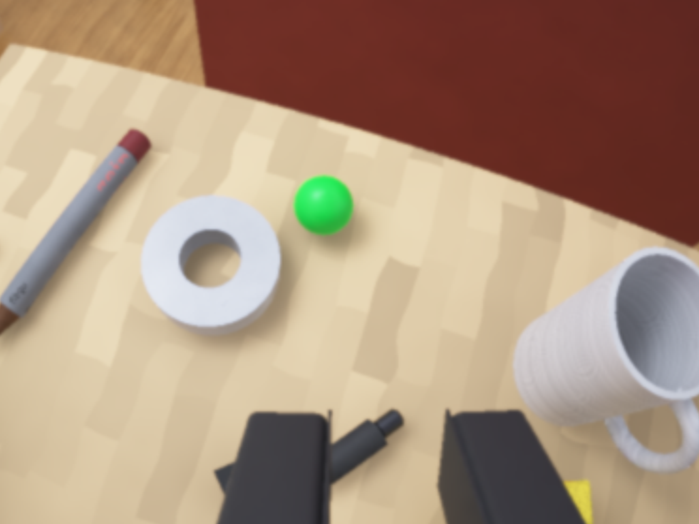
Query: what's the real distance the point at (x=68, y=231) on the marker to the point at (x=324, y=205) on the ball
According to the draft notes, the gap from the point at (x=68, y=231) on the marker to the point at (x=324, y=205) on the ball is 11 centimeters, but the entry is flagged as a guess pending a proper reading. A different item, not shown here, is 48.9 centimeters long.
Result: Between the point at (x=68, y=231) on the marker and the point at (x=324, y=205) on the ball, the distance is 13.7 centimeters.
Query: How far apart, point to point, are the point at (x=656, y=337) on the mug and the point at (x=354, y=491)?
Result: The straight-line distance between the point at (x=656, y=337) on the mug and the point at (x=354, y=491) is 17 centimeters.
